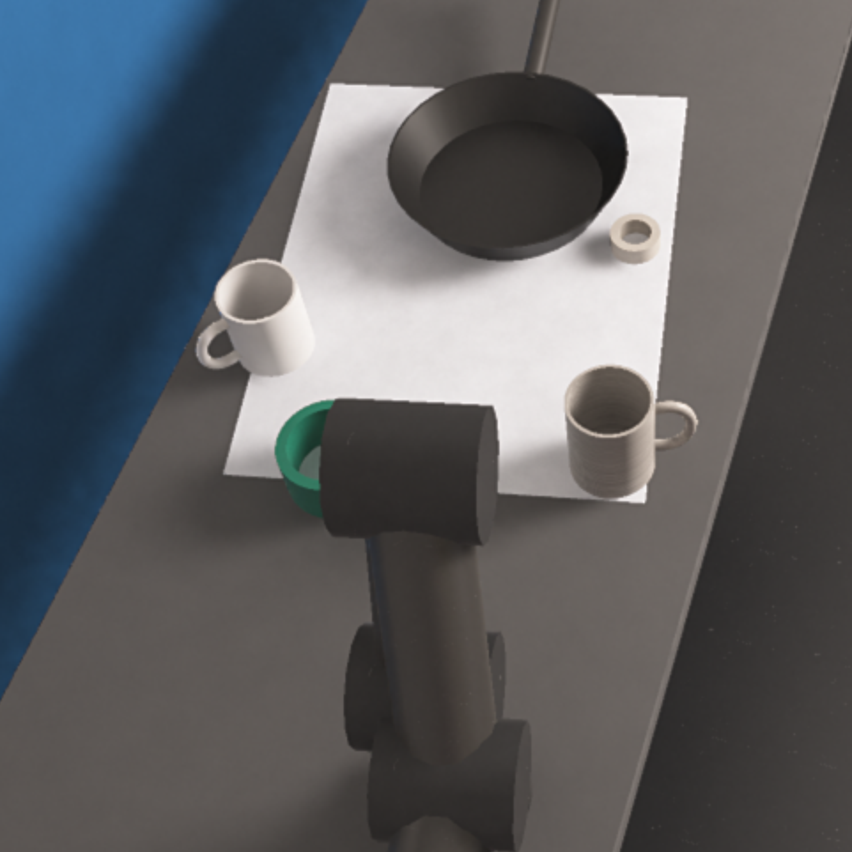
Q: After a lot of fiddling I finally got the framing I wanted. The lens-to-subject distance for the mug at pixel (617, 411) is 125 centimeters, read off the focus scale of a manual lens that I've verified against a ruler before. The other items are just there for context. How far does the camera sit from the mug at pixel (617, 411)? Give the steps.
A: Distance = 125.0 cm (from the question)
No estimate is needed, so the answer is 125.0 cm.
